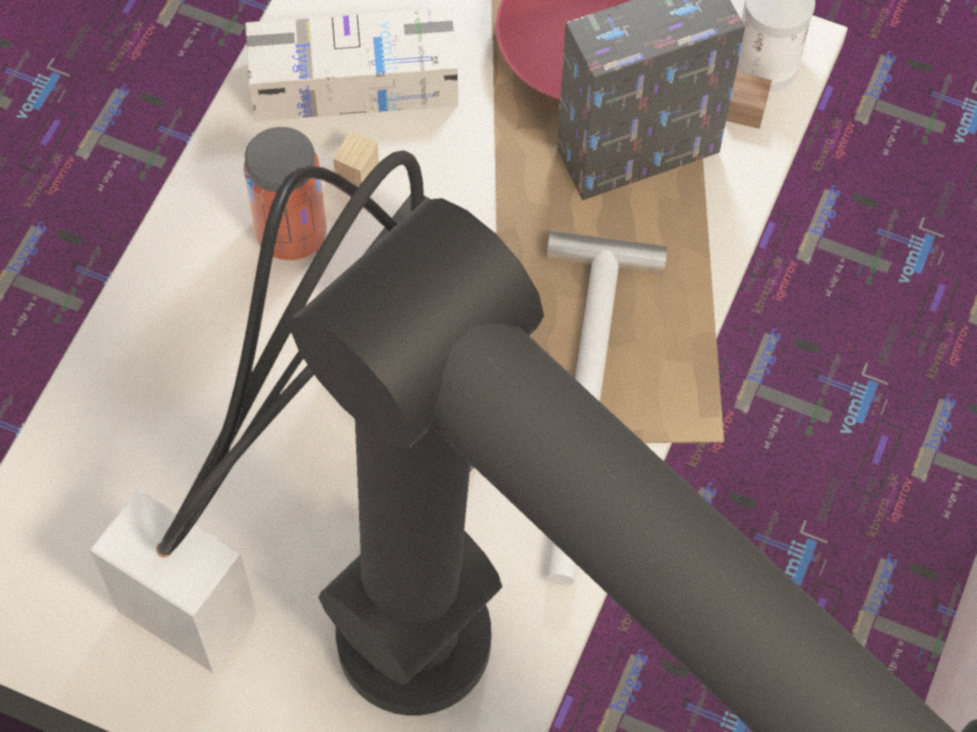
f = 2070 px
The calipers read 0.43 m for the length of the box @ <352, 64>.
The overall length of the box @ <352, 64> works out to 0.43 m.
